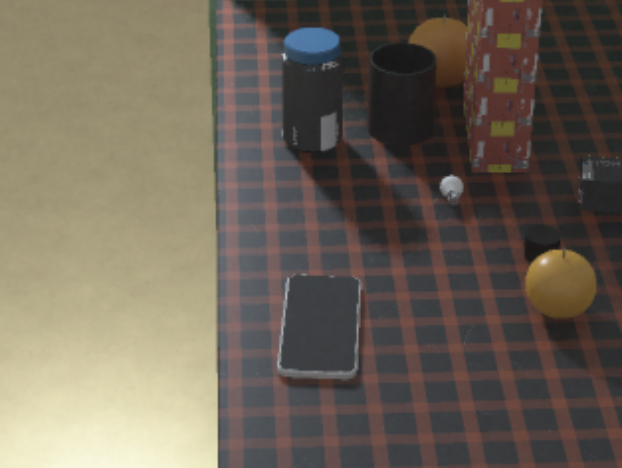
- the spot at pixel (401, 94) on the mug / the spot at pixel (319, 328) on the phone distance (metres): 0.35
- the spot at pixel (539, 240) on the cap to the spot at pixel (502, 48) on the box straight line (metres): 0.21
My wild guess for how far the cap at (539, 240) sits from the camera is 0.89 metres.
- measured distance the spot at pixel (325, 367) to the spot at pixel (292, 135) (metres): 0.38
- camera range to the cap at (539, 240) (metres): 1.63
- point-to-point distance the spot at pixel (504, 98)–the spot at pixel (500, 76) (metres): 0.03
